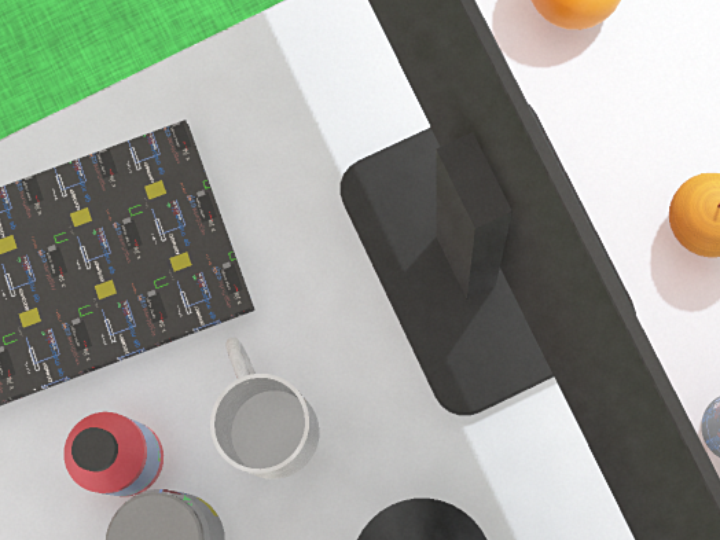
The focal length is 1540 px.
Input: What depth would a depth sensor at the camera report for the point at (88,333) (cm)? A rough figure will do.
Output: about 120 cm
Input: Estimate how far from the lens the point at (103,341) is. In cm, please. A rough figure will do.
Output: about 120 cm
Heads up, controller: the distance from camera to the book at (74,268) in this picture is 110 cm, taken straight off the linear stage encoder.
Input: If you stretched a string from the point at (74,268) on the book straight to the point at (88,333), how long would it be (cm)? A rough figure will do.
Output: about 5 cm
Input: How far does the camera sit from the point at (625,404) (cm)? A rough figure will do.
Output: about 78 cm
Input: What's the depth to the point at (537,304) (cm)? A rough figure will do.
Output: about 93 cm
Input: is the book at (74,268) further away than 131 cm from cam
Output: no
